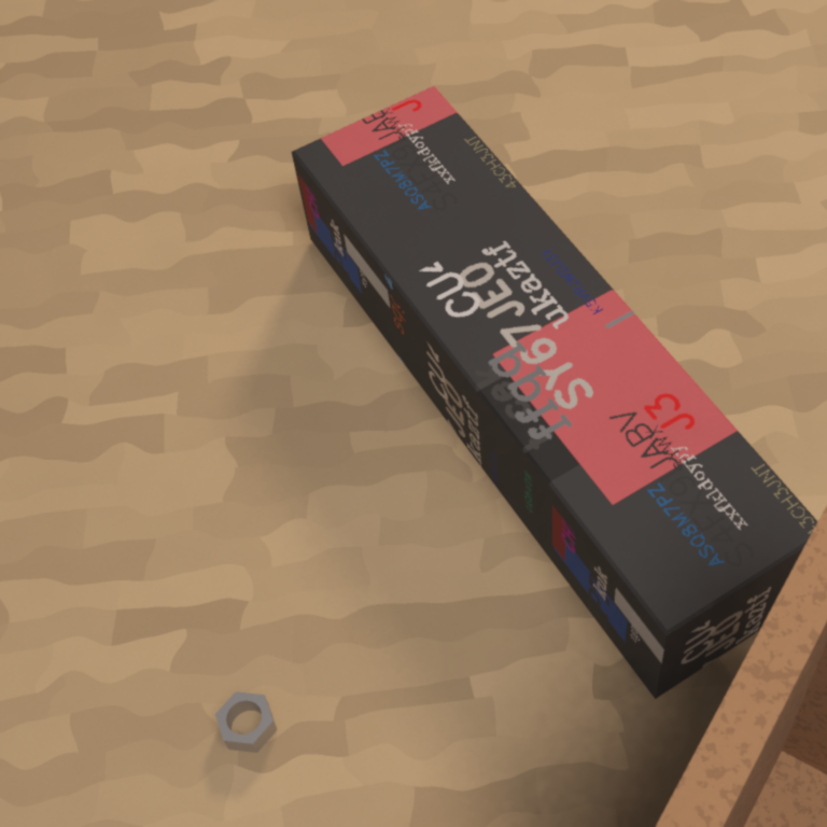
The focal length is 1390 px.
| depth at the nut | 35 cm |
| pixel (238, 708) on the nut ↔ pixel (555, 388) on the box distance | 11.4 cm |
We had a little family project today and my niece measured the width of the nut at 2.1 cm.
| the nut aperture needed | 2.1 cm |
